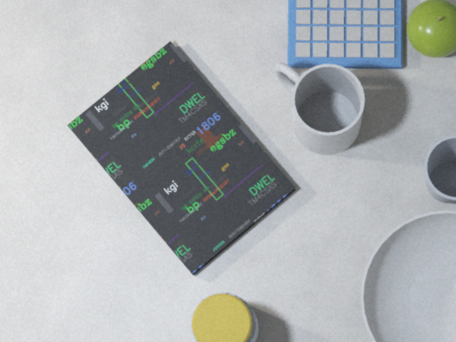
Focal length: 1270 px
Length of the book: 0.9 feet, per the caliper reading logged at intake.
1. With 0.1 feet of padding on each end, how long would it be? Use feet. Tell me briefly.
That comes to 1.1 feet.
